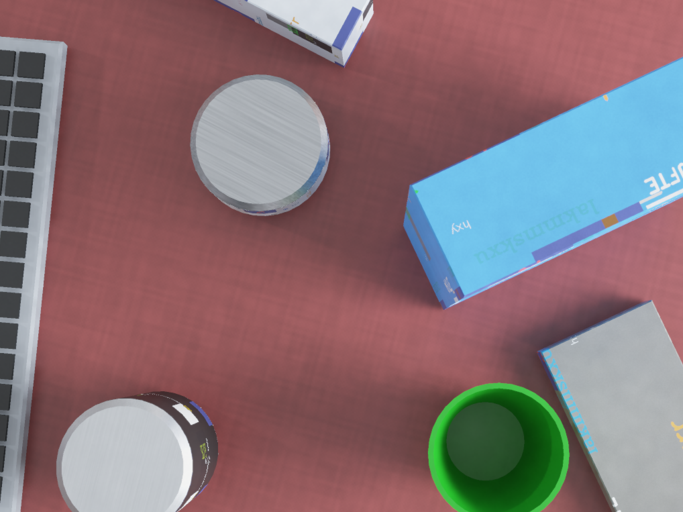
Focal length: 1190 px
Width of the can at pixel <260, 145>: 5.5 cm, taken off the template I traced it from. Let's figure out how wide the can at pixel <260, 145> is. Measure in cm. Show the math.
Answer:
Physical size ≈ 5.5 cm (as stated)
So the width is 5.5 cm.
